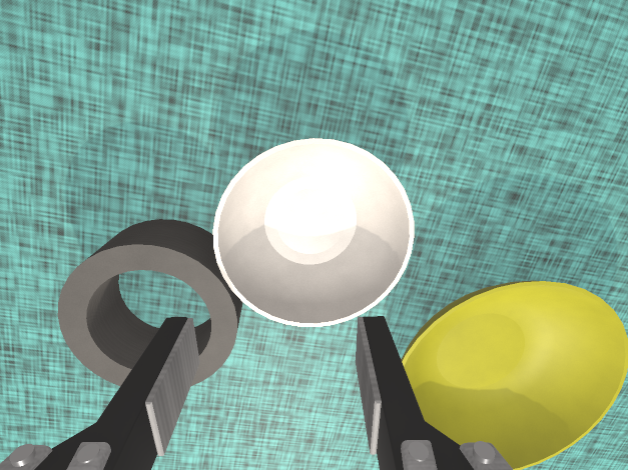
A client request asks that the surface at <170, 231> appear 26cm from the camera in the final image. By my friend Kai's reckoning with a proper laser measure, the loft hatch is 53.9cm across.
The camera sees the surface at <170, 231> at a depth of 23.7cm.
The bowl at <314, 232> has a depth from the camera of 26.5cm.
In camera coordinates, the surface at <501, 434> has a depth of 32.2cm.
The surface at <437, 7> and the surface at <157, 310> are 28.4cm apart.
